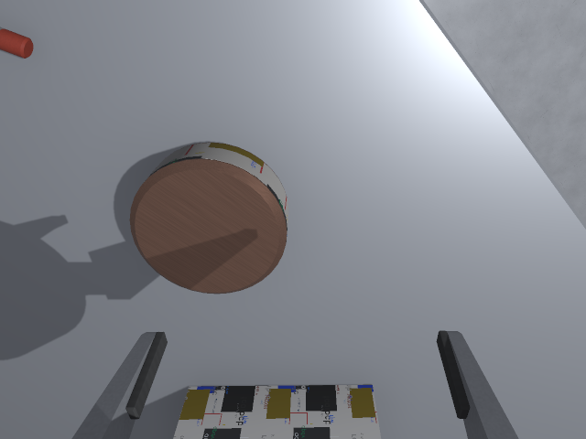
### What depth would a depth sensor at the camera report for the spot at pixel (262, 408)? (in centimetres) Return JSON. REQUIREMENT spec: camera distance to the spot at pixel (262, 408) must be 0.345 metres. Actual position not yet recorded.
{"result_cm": 32.1}

